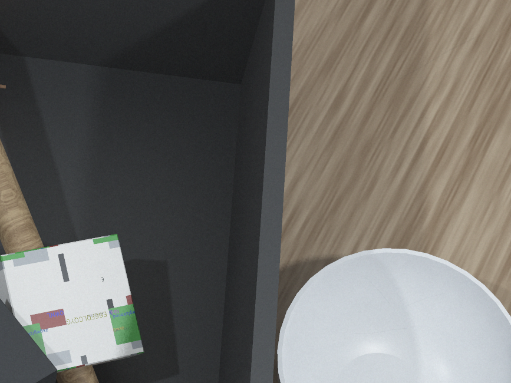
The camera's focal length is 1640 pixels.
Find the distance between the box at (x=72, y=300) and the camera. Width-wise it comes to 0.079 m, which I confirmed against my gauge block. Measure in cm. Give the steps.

Real size = 7.9 cm (as stated)
Edges: (15, 317), (130, 292)
Apparent size = sqrt((130 - 15)**2 + (317 - 292)**2) = 118 px
Depth = focal length * real size / apparent size = 1640 * 7.9 / 118 = 109.8 cm
